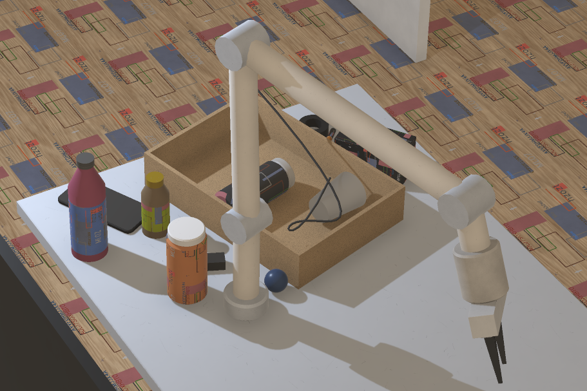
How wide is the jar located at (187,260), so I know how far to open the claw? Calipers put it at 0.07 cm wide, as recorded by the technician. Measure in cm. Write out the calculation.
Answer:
0.07 cm can't be right, so I'll go by the picture.
Distance from the camera: about 356.9 cm
Edge pixels: (166, 260), (207, 260)
Apparent size = 207 - 166 = 41 px
Focal length: about 2190 px
Physical size = distance from the camera * apparent size / focal length = 356.9 * 41 / 2190 = 6.7 cm
